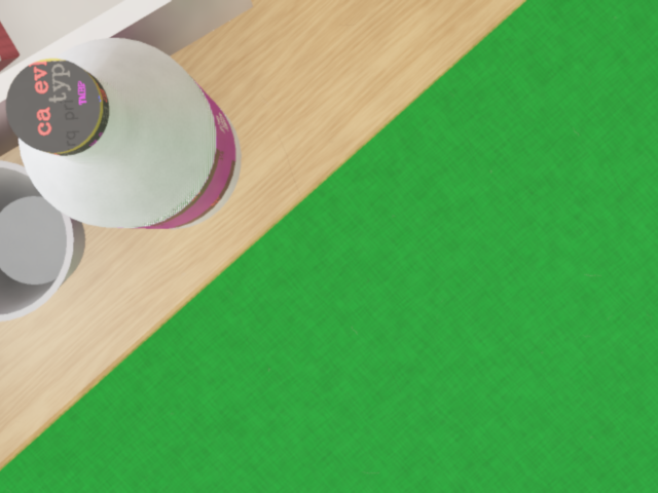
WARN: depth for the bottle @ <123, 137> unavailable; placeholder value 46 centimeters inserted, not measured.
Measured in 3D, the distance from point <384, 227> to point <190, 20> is 99.8 centimeters.
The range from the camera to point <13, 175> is 66.1 centimeters.
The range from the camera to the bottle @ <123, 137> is 48.3 centimeters.
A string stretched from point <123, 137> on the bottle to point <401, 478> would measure 123.2 centimeters.
